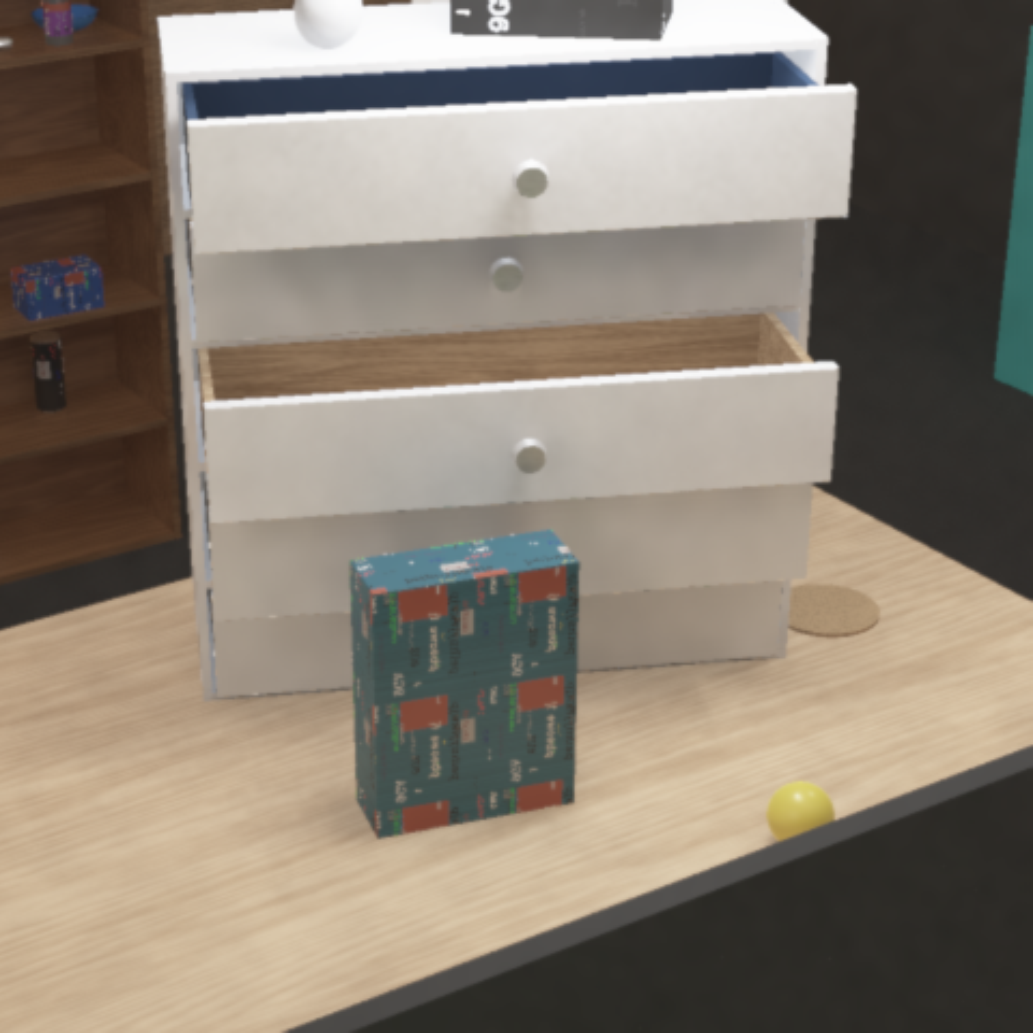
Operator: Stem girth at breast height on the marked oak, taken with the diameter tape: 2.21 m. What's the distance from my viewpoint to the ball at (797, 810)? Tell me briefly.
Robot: Close to 1.73 m.
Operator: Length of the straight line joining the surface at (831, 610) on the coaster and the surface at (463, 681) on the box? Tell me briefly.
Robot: 0.51 m or so.
